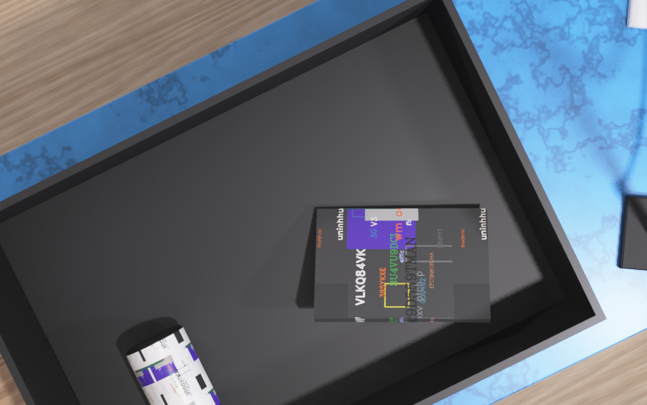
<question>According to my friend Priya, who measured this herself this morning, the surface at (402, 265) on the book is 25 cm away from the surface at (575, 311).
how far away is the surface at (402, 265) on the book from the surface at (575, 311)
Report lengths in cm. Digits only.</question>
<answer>25</answer>
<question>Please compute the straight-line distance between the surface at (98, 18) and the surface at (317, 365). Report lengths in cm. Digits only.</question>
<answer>116</answer>
